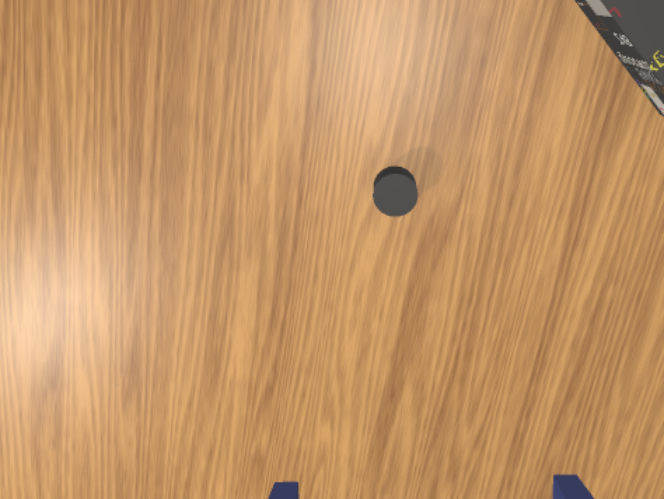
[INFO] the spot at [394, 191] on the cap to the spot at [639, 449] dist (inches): 8.6
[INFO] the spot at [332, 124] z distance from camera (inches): 12.8
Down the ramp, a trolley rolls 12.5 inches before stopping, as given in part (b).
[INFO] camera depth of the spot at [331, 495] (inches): 16.1
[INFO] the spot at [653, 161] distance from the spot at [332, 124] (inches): 6.3
